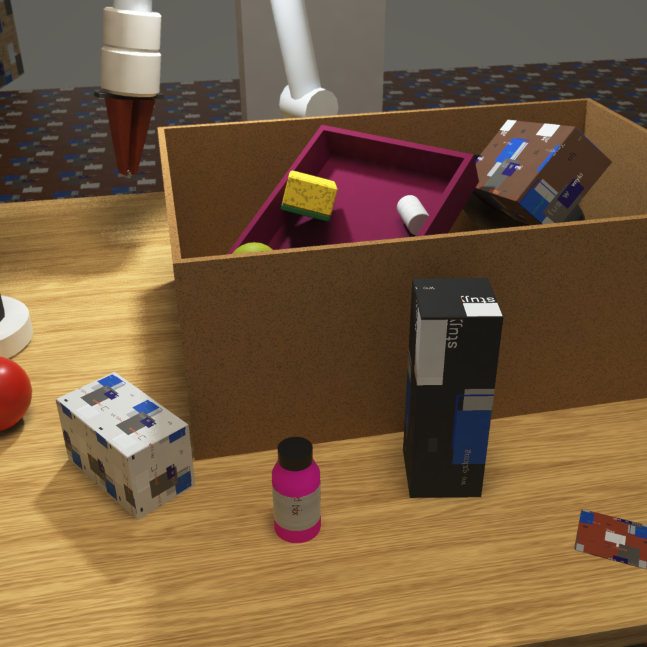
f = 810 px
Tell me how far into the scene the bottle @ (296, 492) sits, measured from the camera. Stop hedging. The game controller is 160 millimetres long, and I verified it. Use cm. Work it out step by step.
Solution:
Physical span: about 4.0 cm
Endpoints: (272, 490), (320, 489)
Apparent span = sqrt((320 - 272)^2 + (490 - 489)^2) = 48 px
Depth = focal length * physical span / apparent span = 810 * 4.0 / 48 = 67.5 cm
